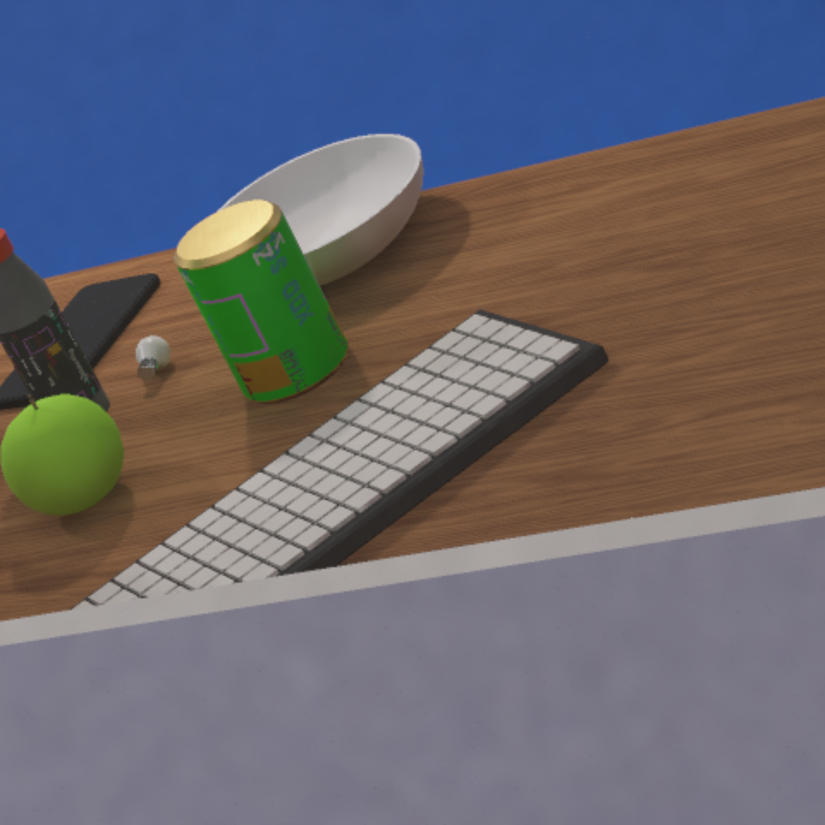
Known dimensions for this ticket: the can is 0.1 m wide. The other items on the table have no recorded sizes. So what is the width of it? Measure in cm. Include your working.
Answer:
True size = 10.0 cm (as stated)
No estimate is needed, so the answer is 10.0 cm.
